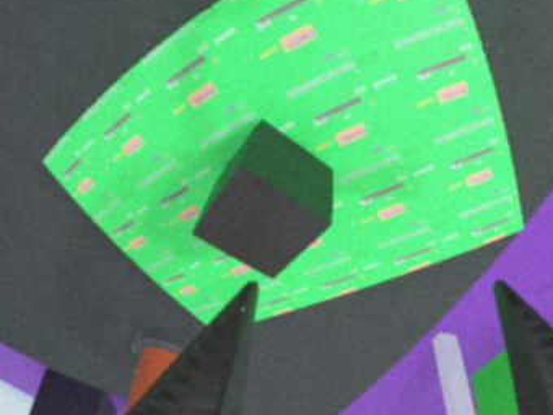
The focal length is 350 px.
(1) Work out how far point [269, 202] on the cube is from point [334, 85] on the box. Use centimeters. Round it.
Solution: 6 centimeters
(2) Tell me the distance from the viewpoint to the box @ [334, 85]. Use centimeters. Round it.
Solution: 15 centimeters
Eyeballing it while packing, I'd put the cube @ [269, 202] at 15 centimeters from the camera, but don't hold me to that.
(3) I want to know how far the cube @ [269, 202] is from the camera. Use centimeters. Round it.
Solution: 14 centimeters
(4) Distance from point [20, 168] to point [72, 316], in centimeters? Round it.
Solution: 23 centimeters
